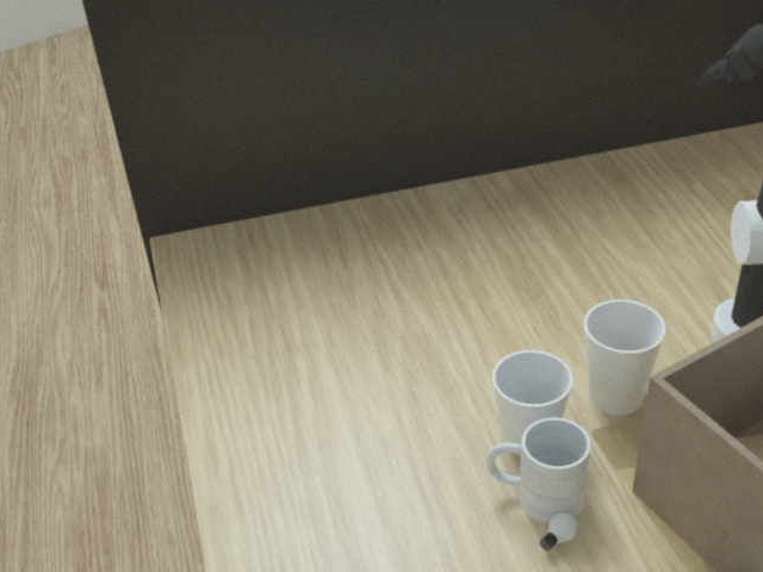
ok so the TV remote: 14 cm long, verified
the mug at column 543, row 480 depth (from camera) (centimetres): 101
